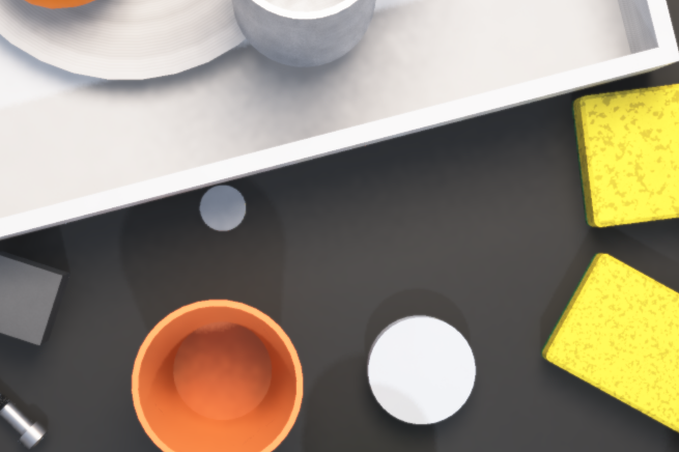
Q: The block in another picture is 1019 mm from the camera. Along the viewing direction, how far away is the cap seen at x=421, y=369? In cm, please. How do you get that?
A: Physical span ≈ 5.5 cm
Edges: (367, 369), (474, 369)
Span in the image = 474 − 367 = 107 px
Focal length ≈ 1940 px
Distance = focal length × physical span / span in the image = 1940 × 5.5 / 107 = 99.7 cm
